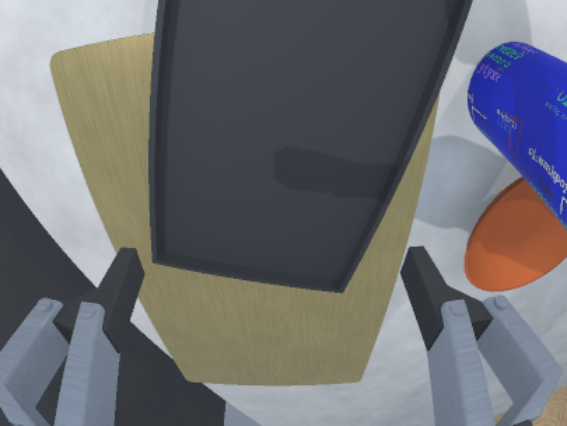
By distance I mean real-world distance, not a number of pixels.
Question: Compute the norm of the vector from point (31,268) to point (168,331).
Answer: around 0.345 meters

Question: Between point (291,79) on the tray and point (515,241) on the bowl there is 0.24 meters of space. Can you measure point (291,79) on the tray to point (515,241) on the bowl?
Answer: 0.24 meters

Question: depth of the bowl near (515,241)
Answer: around 0.259 meters

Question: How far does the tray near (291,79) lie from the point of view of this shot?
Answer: around 0.176 meters

